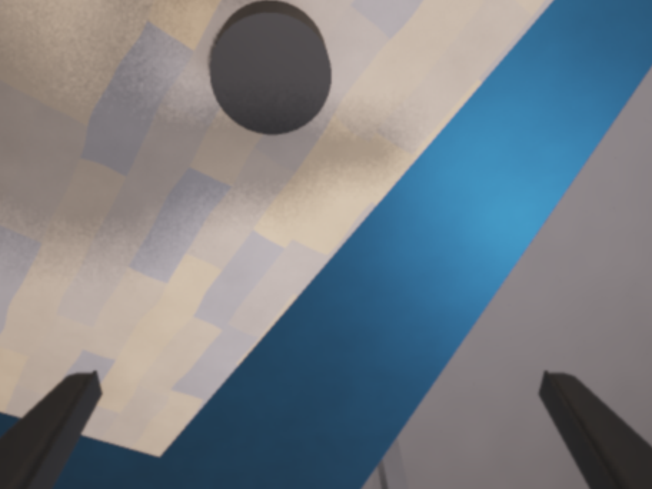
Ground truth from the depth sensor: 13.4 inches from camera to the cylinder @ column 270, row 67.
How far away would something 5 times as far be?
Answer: 67 inches
